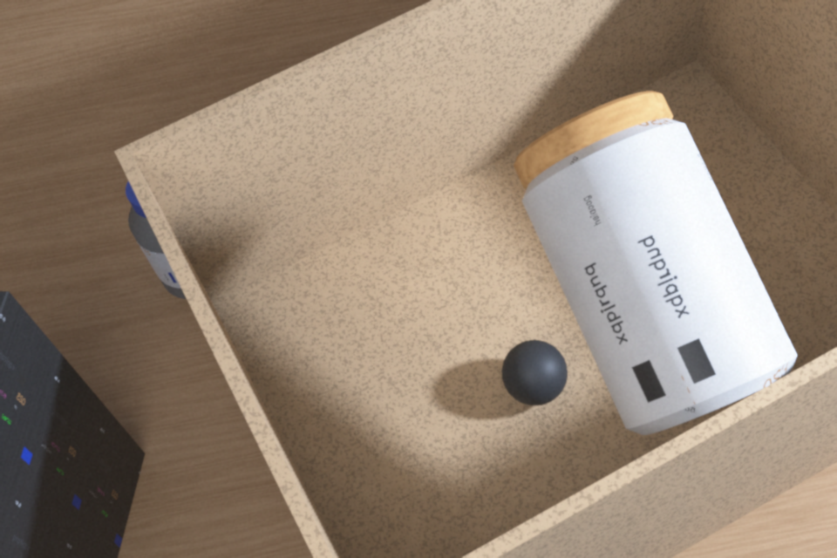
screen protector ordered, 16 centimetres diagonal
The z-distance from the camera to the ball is 67 centimetres.
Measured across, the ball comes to 4 centimetres.
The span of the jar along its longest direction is 15 centimetres.
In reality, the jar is 8 centimetres wide.
